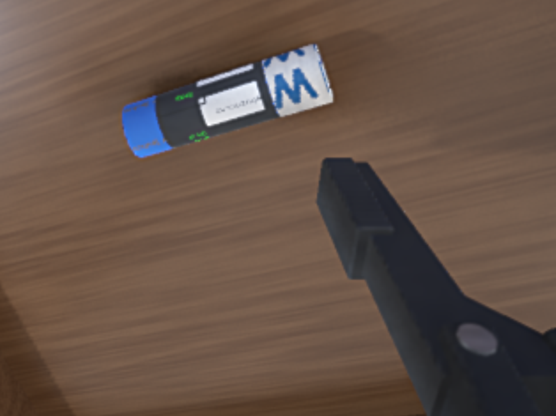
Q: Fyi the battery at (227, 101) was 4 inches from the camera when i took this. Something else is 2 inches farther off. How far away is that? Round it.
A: That comes to 6 inches.
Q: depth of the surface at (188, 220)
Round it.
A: 5 inches from the camera.
